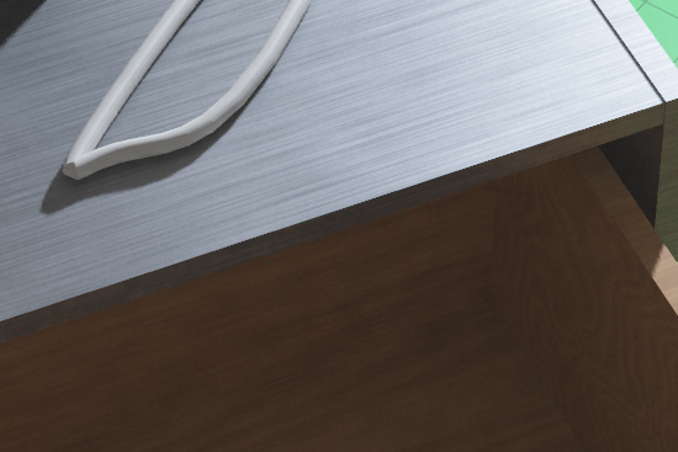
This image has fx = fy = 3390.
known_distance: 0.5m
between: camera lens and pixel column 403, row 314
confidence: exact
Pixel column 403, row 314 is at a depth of 0.5m.
